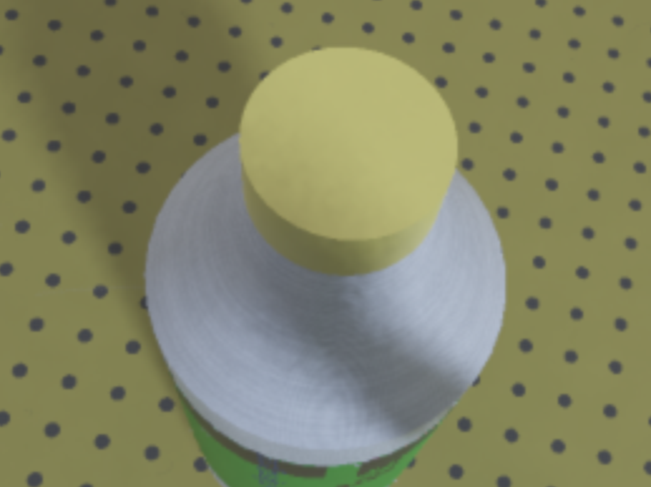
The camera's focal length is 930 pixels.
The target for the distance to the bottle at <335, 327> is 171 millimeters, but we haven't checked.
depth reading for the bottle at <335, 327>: 144 millimeters
